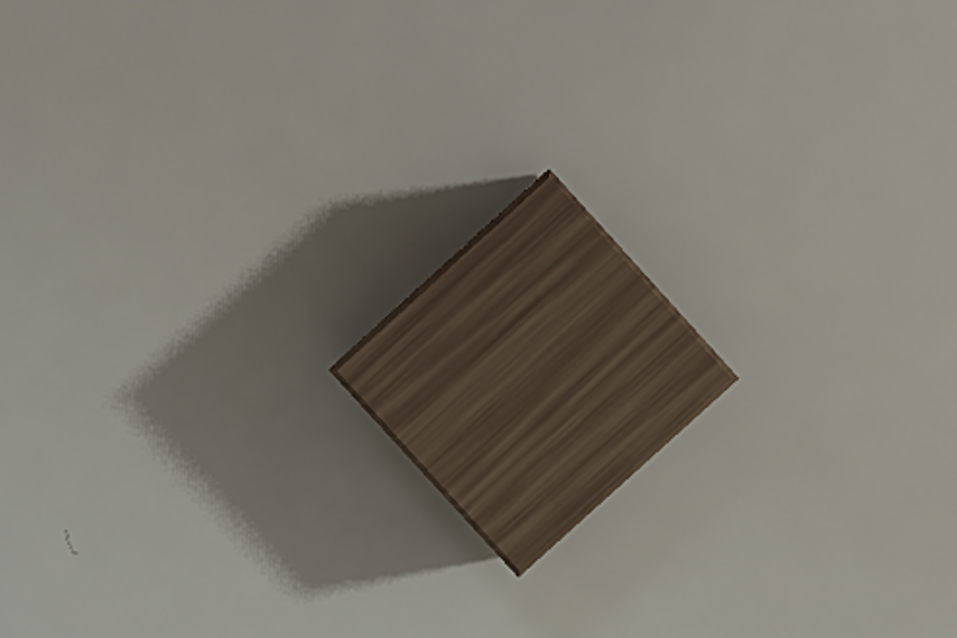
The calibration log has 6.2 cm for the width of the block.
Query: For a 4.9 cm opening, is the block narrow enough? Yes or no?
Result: no
